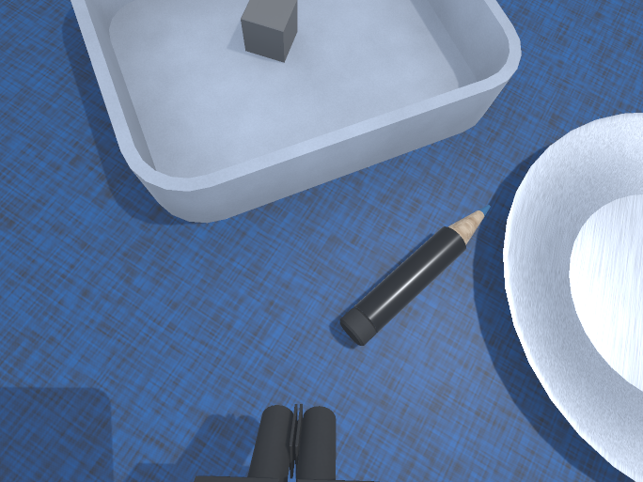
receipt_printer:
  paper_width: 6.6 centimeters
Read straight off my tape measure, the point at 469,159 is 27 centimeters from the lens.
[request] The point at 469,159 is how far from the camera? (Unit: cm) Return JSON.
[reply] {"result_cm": 27}
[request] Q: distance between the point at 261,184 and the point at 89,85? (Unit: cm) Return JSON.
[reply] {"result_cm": 14.4}
